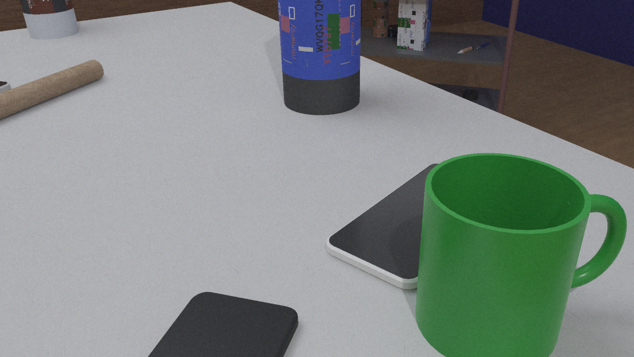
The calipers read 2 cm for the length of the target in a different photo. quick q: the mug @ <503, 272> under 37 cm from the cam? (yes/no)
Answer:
yes
